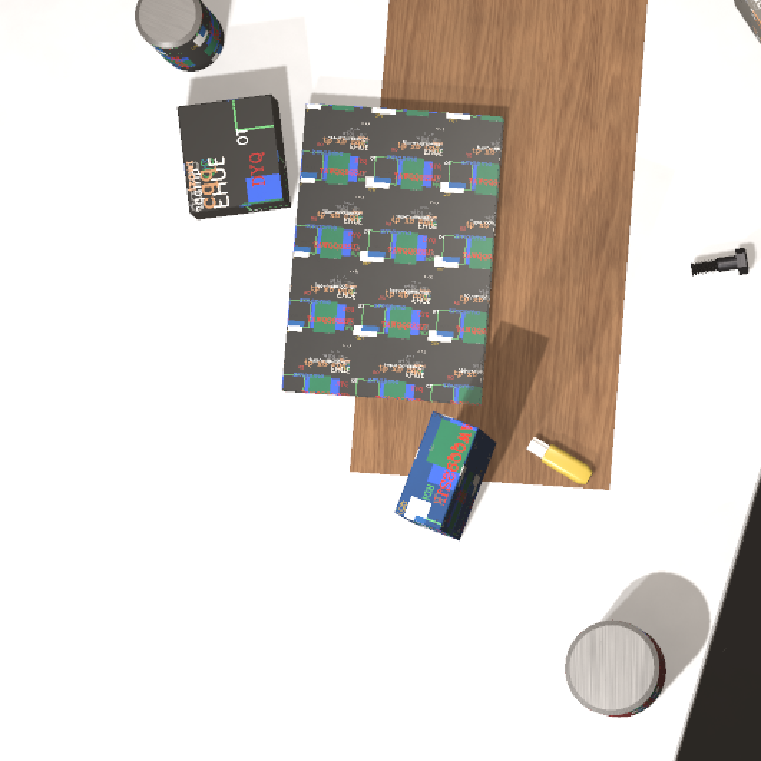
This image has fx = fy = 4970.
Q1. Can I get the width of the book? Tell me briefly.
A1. About 0.5 ft across.

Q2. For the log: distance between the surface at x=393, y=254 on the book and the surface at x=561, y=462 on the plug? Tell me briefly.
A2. Looks like 0.7 ft.

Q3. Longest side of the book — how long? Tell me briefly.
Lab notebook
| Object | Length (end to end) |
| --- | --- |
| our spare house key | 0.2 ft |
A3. About 0.8 ft.

